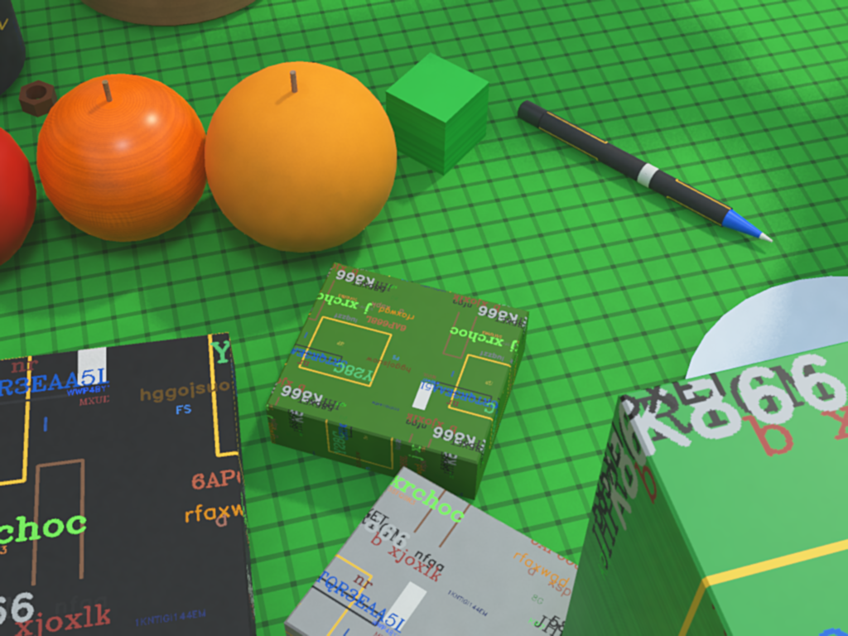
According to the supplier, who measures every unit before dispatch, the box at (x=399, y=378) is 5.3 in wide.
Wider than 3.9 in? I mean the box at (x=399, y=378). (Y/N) Y
